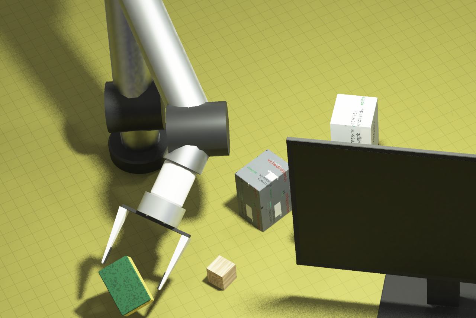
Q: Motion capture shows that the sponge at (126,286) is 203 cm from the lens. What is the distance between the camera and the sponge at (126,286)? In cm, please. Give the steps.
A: Depth = 203.0 cm (from the question)
No estimate is needed, so the answer is 203.0 cm.
